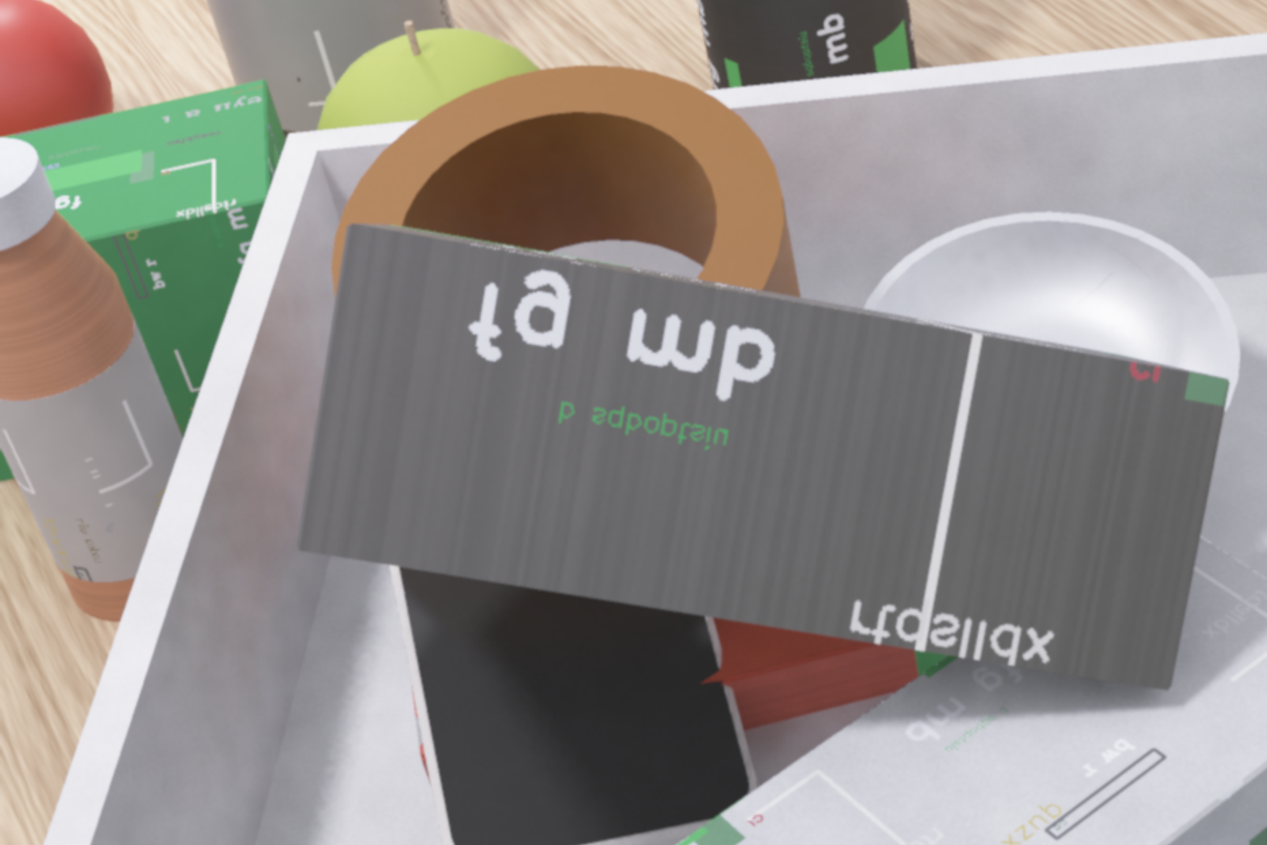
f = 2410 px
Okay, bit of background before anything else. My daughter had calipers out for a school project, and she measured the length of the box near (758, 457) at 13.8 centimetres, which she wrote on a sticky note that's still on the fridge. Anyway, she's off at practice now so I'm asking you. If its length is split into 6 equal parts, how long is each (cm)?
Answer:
2.3
